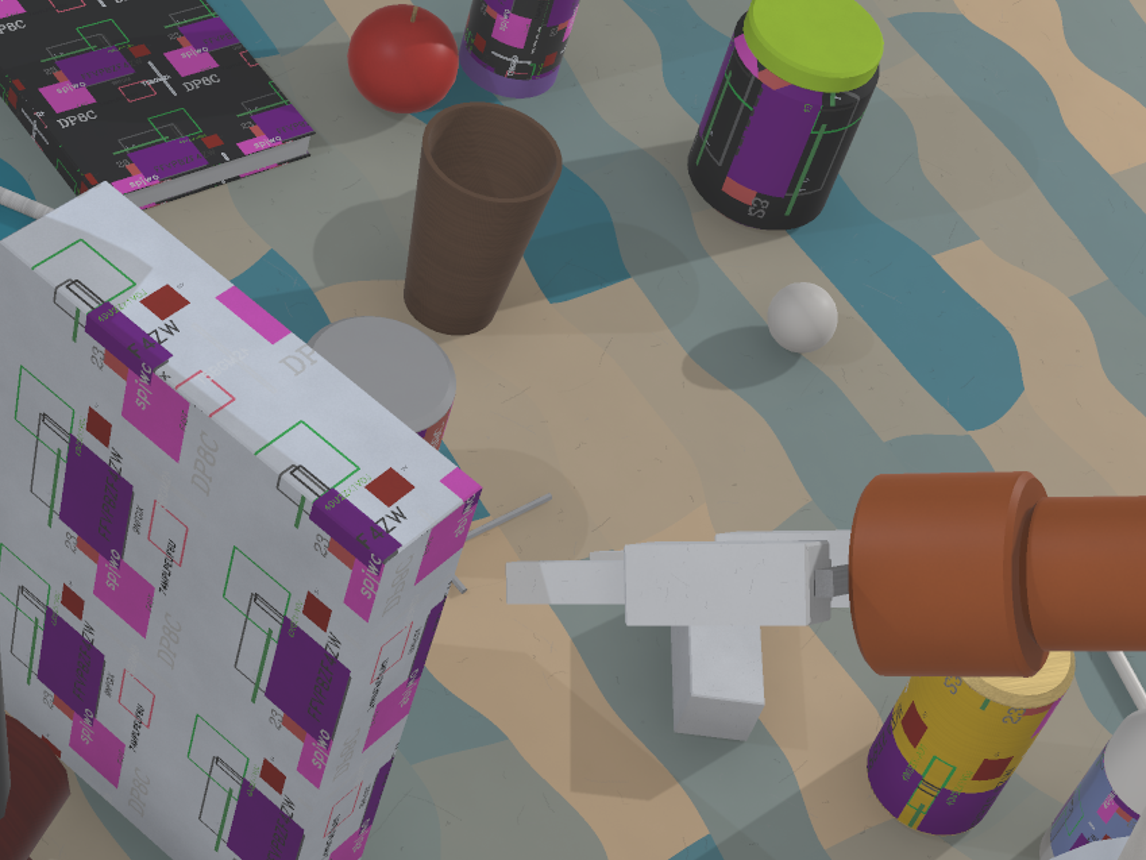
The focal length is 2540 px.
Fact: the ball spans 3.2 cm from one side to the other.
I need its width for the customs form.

3.2 cm

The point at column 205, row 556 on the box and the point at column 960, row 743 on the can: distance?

31.5 cm

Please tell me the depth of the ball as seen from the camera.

115.2 cm

